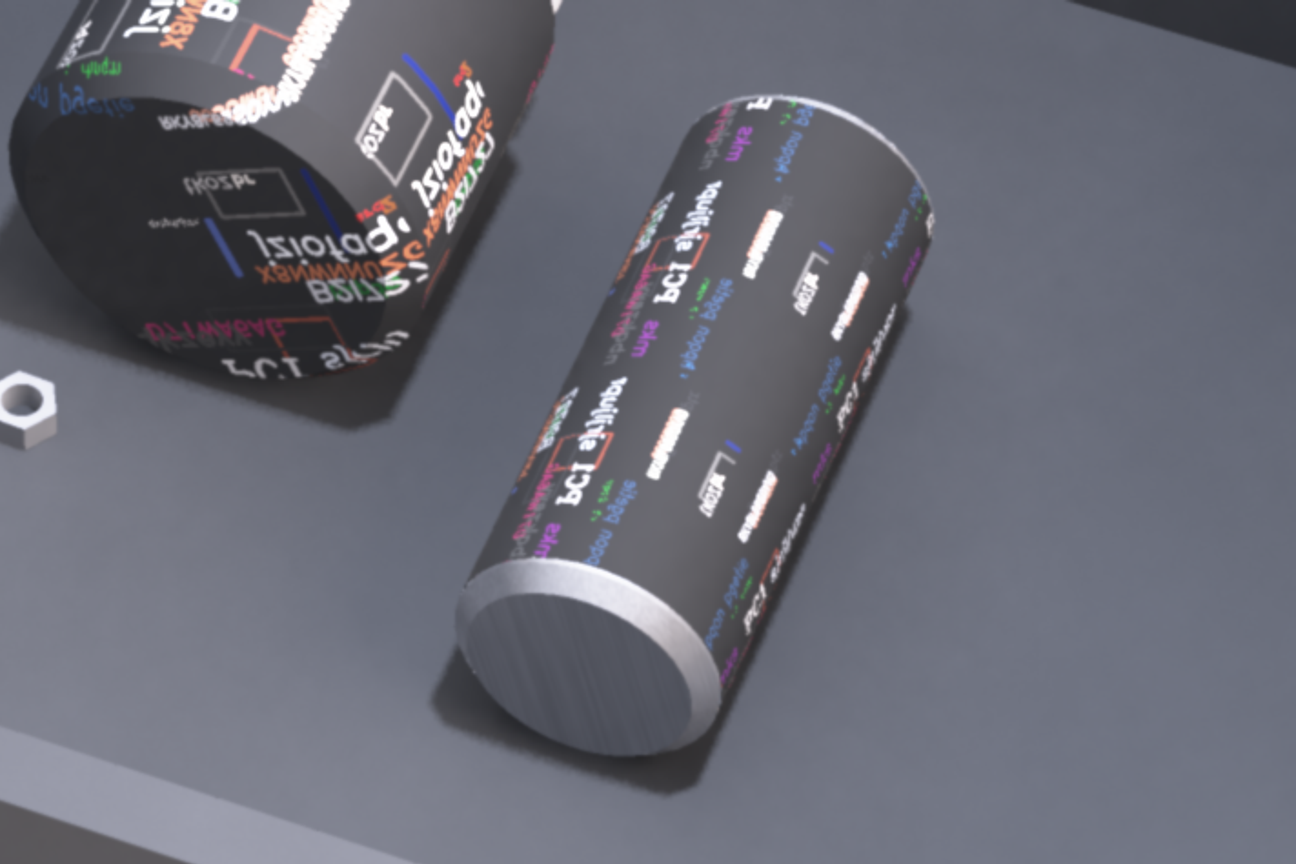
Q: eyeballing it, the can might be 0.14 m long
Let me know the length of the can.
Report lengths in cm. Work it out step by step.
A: Distance from the camera ≈ 132.2 cm
Endpoints: (548, 737), (852, 116)
Span in pixels = √((852 − 548)² + (737 − 116)²) = 691 px
Focal length ≈ 6900 px
Actual span = distance from the camera × span in pixels ÷ focal length = 132.2 × 691 ÷ 6900 = 13.2 cm
